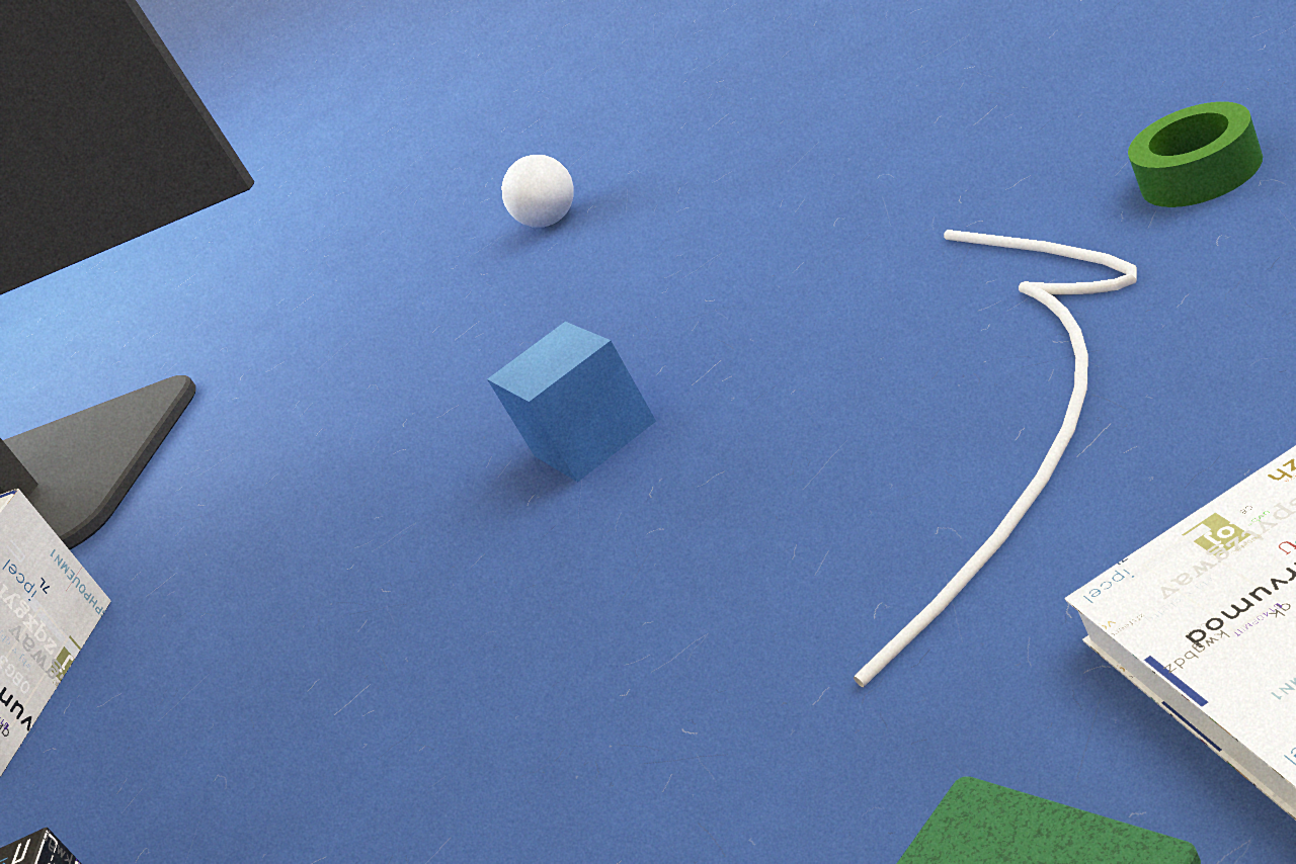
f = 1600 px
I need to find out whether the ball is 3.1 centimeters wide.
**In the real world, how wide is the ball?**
Around 4.2 centimeters, I'd say.

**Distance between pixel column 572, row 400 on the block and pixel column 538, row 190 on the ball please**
Close to 28.3 centimeters.

